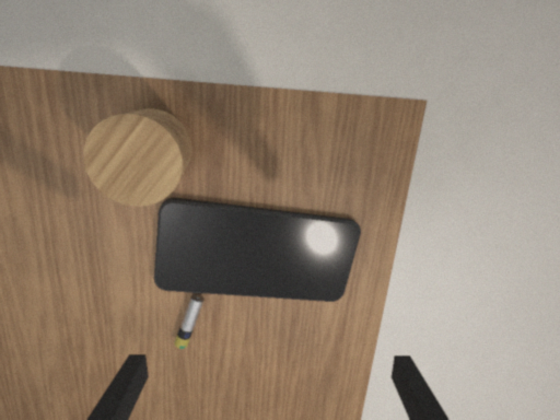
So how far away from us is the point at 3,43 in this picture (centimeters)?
18.1 cm
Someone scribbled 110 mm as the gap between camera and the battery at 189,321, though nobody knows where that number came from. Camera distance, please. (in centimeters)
24.5 cm
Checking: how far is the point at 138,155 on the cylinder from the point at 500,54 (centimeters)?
24.2 cm
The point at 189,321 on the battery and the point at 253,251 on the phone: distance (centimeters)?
7.2 cm
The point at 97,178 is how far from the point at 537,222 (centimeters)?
32.8 cm
